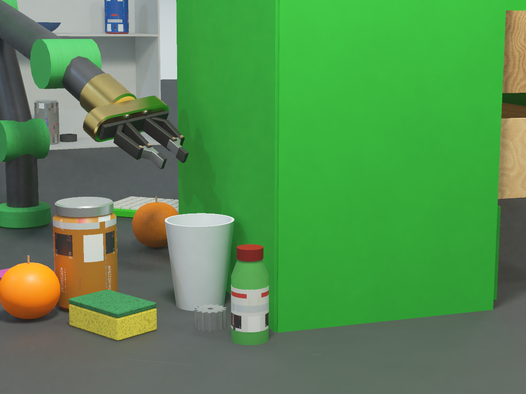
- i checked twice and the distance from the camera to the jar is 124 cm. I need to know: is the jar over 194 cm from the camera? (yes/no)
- No.
